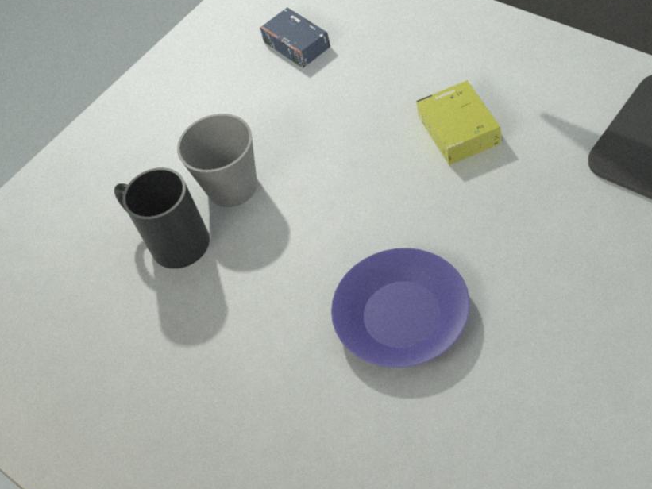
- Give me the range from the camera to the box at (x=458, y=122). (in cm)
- Approx. 108cm
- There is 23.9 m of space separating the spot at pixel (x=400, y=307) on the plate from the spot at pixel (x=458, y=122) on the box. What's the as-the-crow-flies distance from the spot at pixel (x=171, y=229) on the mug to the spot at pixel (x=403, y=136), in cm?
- Approx. 30.2cm
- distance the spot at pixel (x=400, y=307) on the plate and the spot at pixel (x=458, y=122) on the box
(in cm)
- I think there's been a mix-up: it looks like 23.9cm, not 23.9 m.
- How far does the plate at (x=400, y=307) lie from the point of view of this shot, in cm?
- Approx. 98.3cm
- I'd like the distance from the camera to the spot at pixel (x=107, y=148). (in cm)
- Approx. 119.4cm
